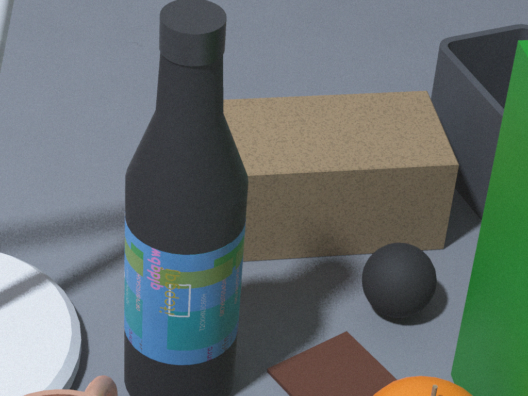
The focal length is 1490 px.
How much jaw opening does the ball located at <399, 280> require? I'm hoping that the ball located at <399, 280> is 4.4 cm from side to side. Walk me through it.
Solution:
Depth: about 84.3 cm
Edges: (361, 280), (436, 280)
Apparent span = 436 - 361 = 75 px
True span = depth * apparent span / focal length = 84.3 * 75 / 1490 = 4.2 cm
